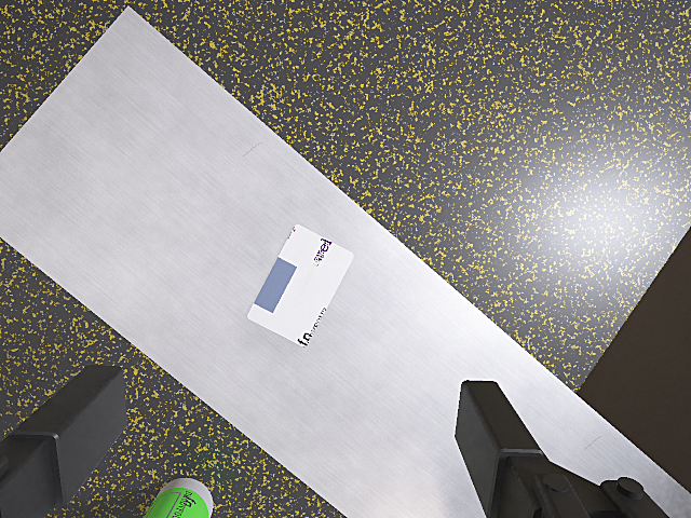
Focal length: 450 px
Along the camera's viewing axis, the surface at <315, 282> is 364 millimetres out.
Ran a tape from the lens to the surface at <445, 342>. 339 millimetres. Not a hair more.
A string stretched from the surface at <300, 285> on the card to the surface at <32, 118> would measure 222 millimetres.
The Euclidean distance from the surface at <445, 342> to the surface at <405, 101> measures 182 millimetres.
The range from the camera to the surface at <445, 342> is 339 millimetres.
